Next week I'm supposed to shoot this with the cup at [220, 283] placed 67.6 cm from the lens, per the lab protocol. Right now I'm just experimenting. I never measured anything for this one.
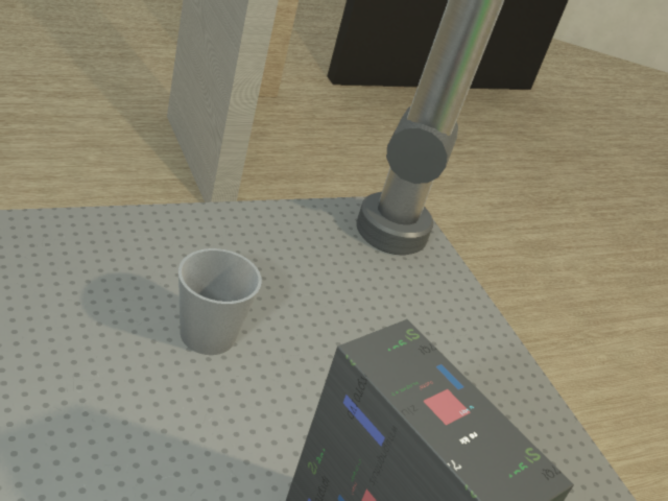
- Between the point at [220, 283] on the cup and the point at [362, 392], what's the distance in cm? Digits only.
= 32.8
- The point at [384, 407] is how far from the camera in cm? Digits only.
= 58.1
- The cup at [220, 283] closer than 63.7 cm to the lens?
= no
